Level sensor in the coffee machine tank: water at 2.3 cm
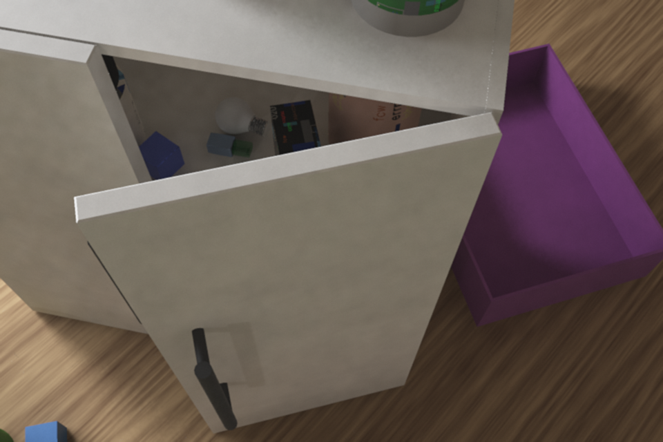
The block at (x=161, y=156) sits 55 cm from the camera.
